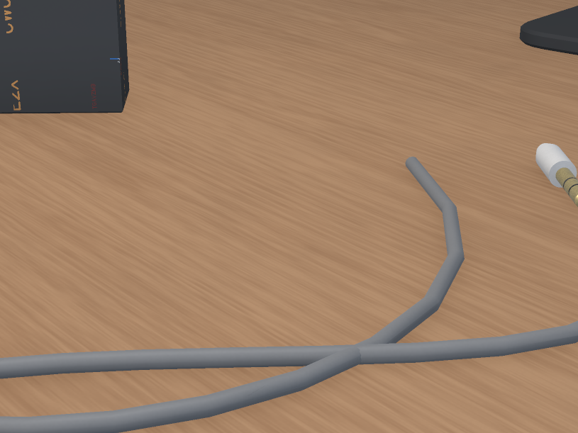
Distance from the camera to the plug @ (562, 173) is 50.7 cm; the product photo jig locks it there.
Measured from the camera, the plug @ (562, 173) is 50.7 cm away.
